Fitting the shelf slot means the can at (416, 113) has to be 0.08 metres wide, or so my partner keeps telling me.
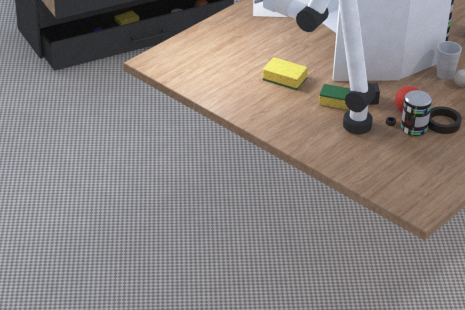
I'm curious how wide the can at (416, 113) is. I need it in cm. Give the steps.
Depth ≈ 335.9 cm
Endpoints: (403, 111), (429, 115)
Size in pixels = √((429 − 403)² + (115 − 111)²) = 26 px
Focal length ≈ 1230 px
True size = depth × size in pixels ÷ focal length = 335.9 × 26 ÷ 1230 = 7.1 cm
